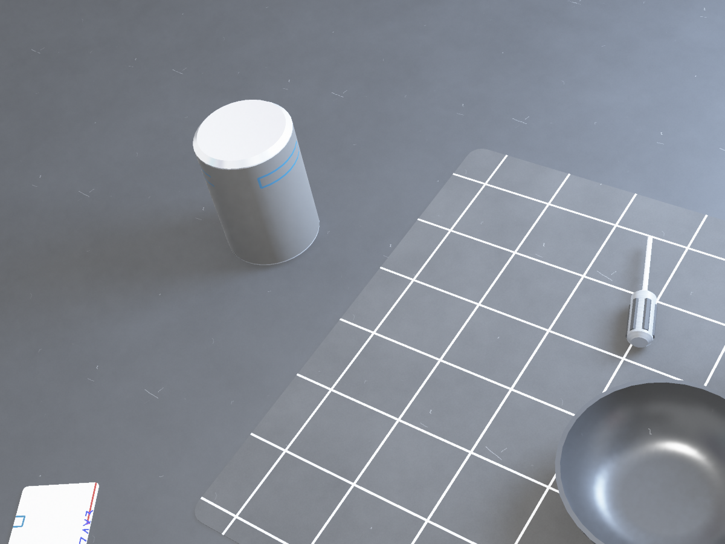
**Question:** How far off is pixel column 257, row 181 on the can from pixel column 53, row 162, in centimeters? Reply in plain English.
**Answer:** The distance is about 28.3 centimeters.

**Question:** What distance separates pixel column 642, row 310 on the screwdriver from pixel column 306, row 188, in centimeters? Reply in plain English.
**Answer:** Close to 26.2 centimeters.

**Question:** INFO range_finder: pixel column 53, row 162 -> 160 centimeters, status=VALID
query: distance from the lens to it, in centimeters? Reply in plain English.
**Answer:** The camera is 160 centimeters from pixel column 53, row 162.

